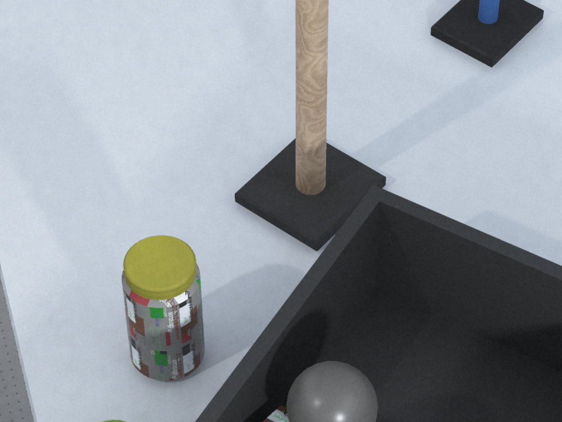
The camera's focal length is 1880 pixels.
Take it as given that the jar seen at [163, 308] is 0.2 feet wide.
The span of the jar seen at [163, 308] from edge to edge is 0.2 feet.
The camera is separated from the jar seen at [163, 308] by 4.8 feet.
